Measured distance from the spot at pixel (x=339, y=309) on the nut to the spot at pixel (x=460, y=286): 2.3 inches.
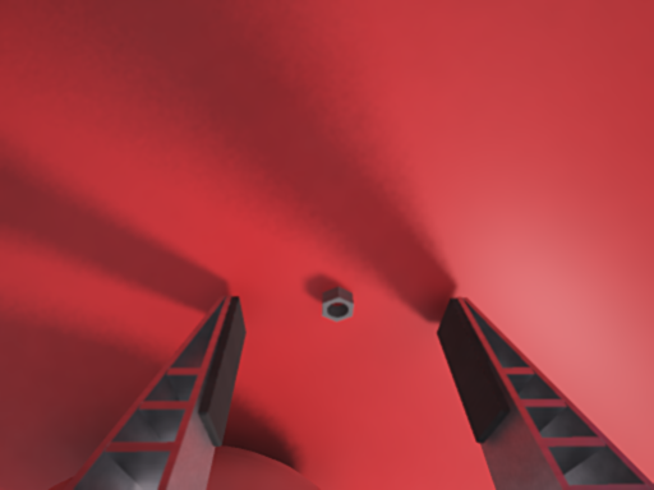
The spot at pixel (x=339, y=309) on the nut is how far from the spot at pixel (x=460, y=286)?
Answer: The Euclidean distance from the spot at pixel (x=339, y=309) on the nut to the spot at pixel (x=460, y=286) measures 2.3 inches.
